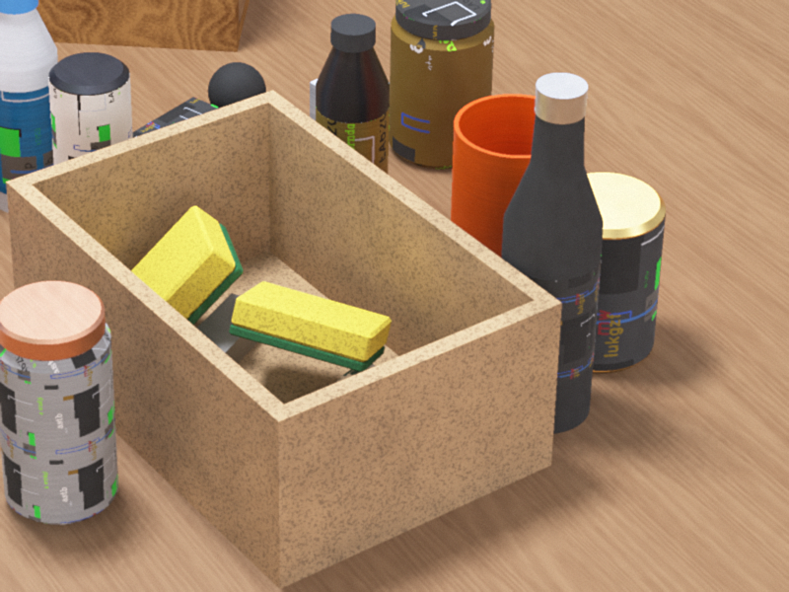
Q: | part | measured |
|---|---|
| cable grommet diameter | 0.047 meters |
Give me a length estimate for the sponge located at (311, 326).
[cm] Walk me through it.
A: Depth ≈ 162.9 cm
Edge pixels: (234, 304), (384, 347)
Apparent span = √((384 - 234)² + (347 - 304)²) = 156 px
Focal length ≈ 2660 px
True span = depth · apparent span / focal length = 162.9 · 156 / 2660 = 9.6 cm
